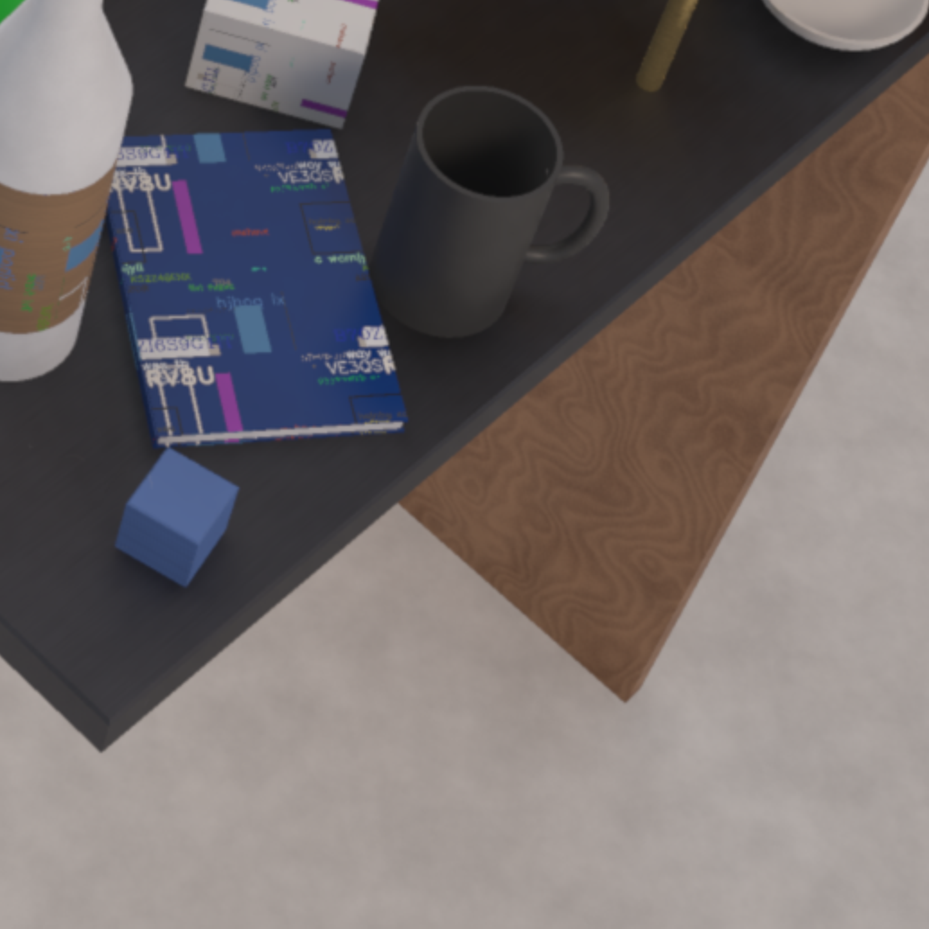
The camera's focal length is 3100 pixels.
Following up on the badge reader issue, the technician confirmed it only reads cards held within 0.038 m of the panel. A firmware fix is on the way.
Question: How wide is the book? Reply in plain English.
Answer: The physical width of the book comes out to 0.13 m.

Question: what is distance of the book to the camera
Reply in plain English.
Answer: Seen from the camera, the book lies at a depth of 1.6 m.

